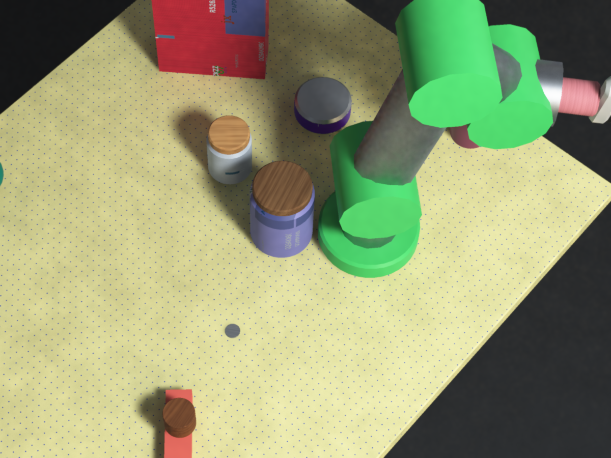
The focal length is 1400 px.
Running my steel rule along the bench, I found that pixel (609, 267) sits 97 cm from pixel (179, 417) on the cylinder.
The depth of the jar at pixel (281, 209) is 152 cm.
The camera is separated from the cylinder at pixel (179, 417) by 146 cm.
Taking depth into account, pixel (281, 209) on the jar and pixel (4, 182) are 36 cm apart.
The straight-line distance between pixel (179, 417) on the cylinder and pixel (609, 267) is 97 cm.
